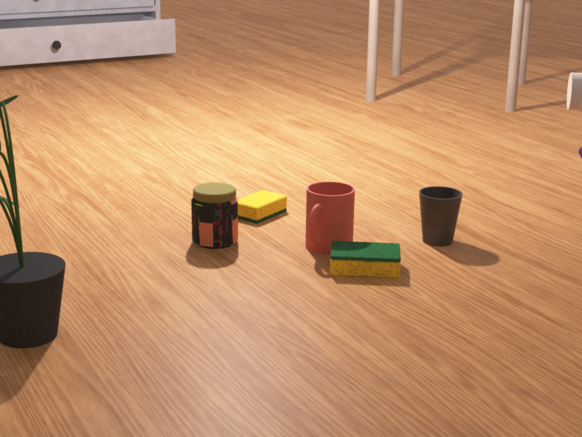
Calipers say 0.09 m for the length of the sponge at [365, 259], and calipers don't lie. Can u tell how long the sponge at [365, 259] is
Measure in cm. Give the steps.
Real size = 9.0 cm (given)
No estimate is needed, so the answer is 9.0 cm.
